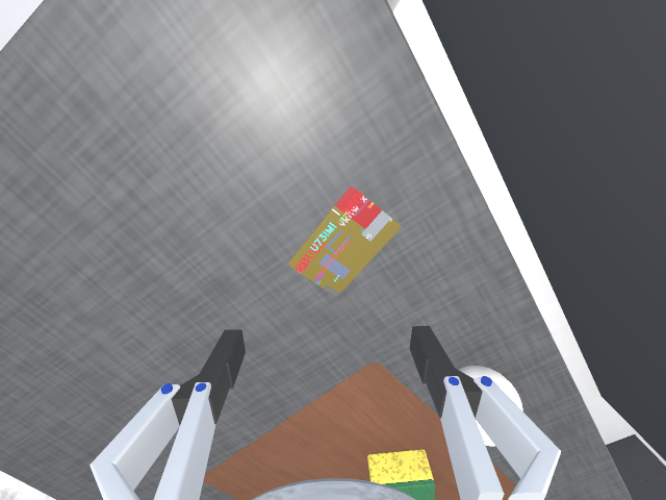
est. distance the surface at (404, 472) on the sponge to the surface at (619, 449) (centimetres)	177
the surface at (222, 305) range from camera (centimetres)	27
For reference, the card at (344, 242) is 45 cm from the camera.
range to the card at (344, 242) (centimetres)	45
